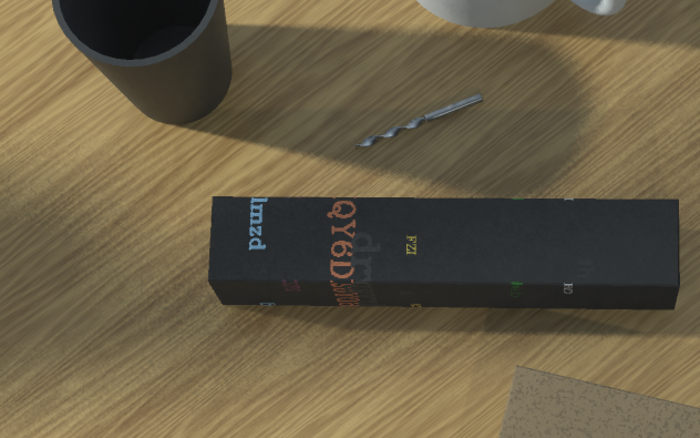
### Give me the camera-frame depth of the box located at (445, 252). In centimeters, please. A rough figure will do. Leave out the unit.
90

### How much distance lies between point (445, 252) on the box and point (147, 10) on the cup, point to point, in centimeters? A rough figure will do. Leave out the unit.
18

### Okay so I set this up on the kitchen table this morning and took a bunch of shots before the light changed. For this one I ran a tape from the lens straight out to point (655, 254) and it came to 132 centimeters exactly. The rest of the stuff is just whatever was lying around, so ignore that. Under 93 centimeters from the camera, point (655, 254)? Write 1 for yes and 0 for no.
0

